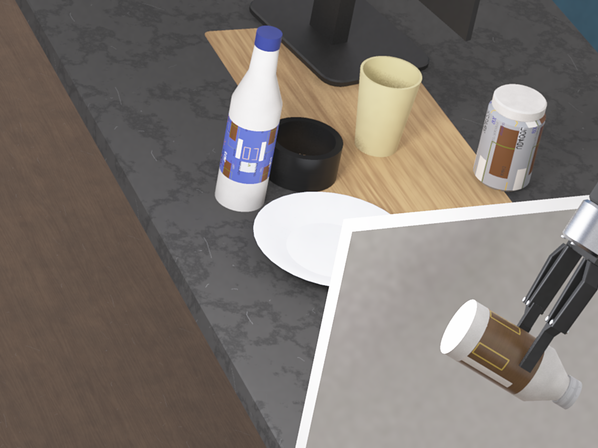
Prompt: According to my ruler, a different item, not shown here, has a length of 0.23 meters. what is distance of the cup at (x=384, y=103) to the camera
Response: ~3.06 meters

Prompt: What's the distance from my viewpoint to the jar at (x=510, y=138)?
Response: ~3.04 meters

